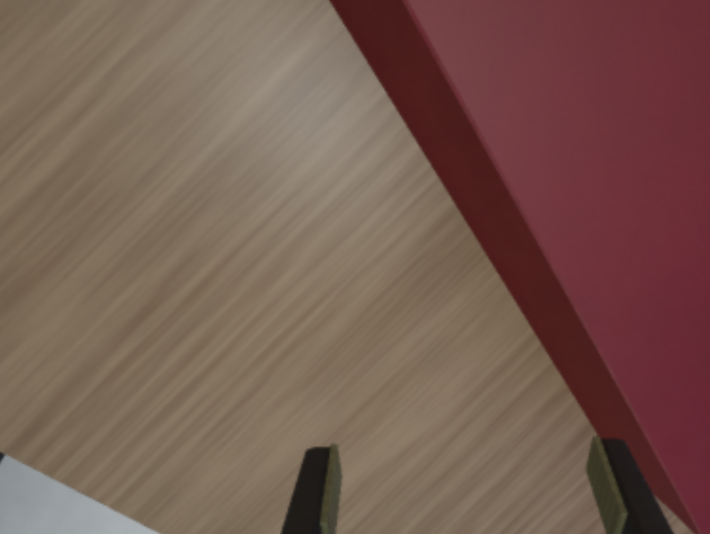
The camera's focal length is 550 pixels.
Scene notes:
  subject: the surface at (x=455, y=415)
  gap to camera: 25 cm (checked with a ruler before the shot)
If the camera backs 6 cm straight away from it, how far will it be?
That would be 31 cm.

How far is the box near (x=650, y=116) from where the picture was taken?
Depth: 14.6 cm.

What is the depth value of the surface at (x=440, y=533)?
The depth is 27 cm.

